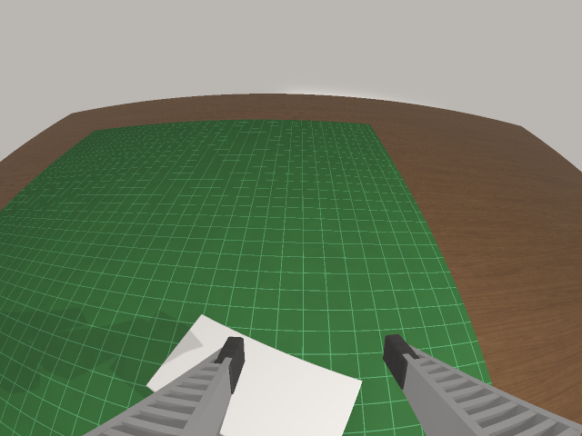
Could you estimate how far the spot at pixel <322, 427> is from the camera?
~16.9 cm.

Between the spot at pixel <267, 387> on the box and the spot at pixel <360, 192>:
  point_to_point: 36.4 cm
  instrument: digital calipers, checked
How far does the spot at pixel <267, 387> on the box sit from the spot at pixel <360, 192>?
36.4 cm.

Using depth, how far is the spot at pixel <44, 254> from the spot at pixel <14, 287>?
~7.6 cm.

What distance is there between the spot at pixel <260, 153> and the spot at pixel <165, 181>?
~20.4 cm.

